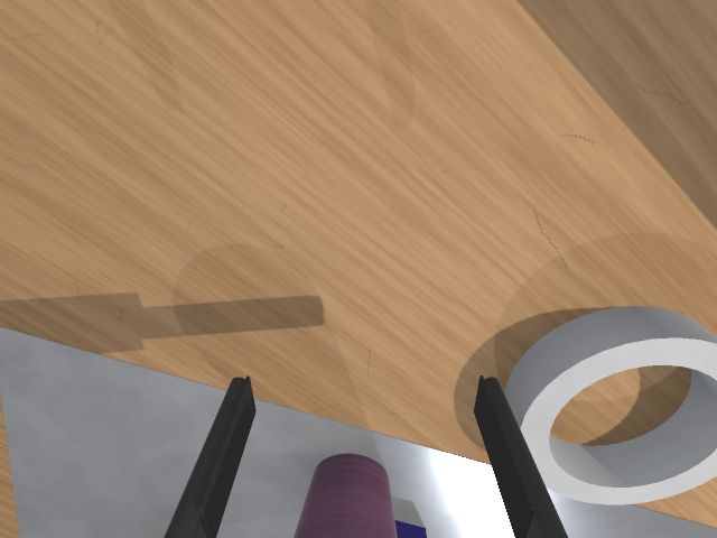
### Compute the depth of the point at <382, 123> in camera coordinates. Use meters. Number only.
0.142

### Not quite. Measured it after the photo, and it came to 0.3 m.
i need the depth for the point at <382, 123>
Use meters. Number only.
0.3

